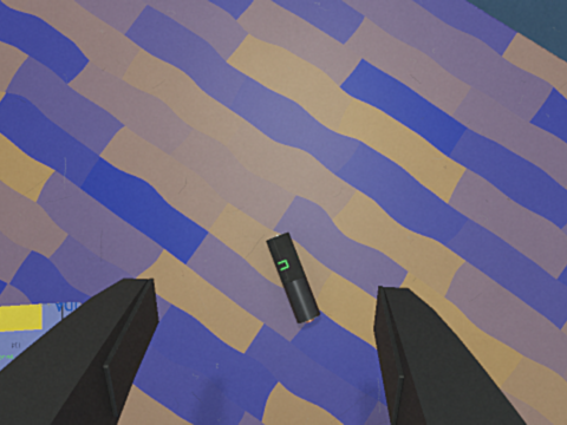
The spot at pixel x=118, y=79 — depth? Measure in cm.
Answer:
29.9 cm
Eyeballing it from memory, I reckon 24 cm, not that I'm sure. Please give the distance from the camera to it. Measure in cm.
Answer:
29.9 cm
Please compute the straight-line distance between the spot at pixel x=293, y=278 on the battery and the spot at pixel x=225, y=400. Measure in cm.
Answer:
8.2 cm
